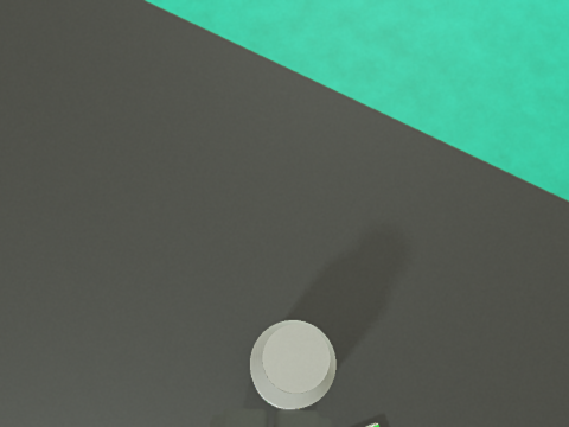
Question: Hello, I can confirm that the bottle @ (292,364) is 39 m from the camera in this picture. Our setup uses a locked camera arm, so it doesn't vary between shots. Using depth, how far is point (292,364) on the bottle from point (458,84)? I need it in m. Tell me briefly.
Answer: Looks like 1.282 m.

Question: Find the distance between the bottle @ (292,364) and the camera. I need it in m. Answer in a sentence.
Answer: I think there's been a mix-up: it looks like 0.28 m, not 39 m.

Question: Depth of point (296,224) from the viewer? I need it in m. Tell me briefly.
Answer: I'd estimate 0.416 m.

